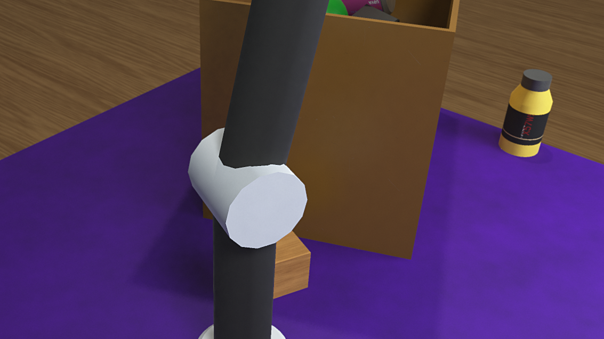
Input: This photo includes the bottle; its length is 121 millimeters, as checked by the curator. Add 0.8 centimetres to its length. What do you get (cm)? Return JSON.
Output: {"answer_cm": 12.9}
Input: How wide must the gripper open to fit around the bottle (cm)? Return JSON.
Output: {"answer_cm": 5.3}
